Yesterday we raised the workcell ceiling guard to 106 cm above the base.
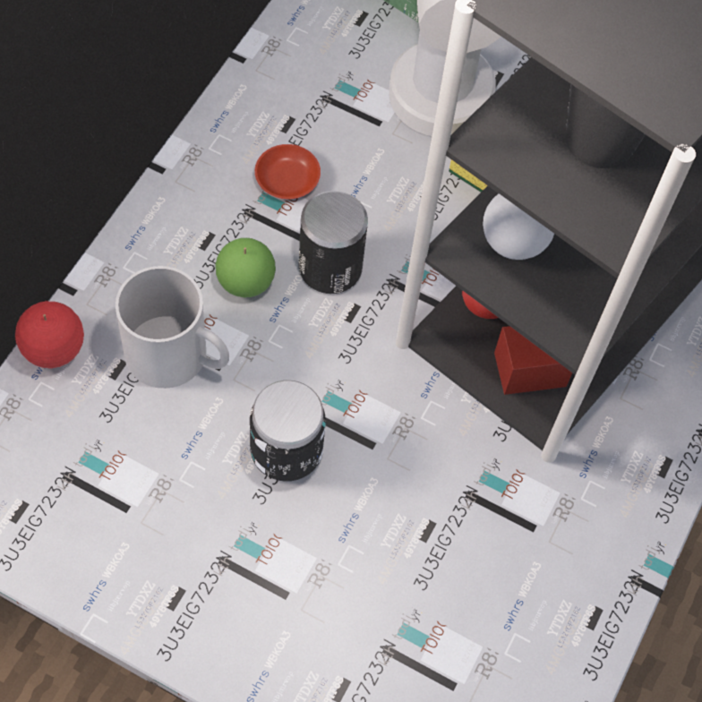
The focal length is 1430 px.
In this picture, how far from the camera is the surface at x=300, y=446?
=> approx. 146 cm
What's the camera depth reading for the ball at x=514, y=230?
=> approx. 140 cm
